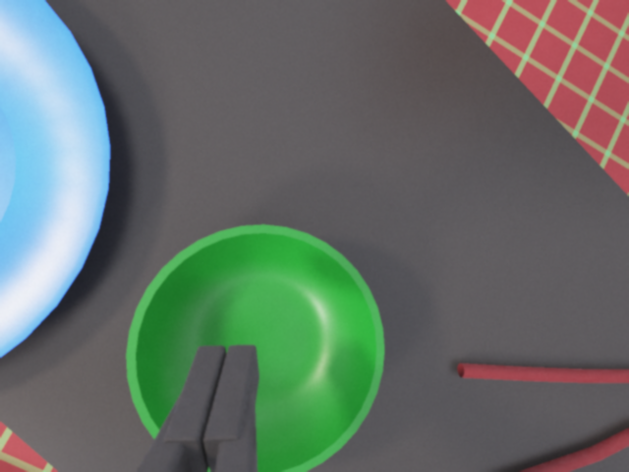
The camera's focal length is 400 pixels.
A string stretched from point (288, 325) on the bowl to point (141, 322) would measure 0.06 m.
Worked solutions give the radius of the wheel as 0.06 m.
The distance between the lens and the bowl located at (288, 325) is 0.17 m.
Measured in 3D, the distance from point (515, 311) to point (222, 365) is 0.14 m.
